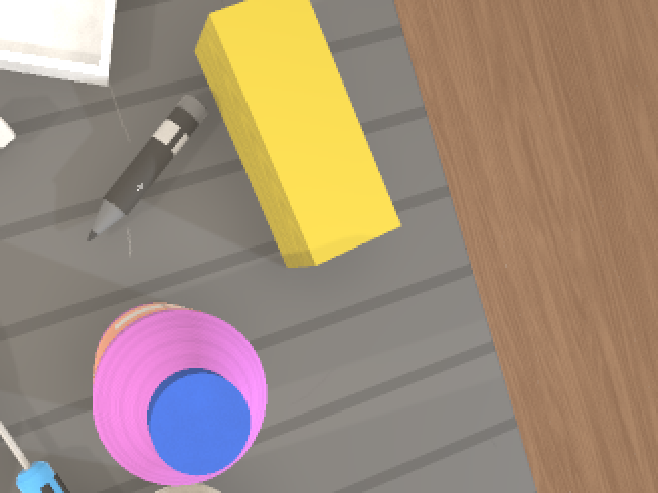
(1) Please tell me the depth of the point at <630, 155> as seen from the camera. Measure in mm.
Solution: 1362 mm
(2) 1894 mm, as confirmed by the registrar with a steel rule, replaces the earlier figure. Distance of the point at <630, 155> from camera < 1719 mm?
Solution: Nope
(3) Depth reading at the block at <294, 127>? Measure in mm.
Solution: 424 mm
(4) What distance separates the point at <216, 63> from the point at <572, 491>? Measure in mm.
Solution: 1708 mm
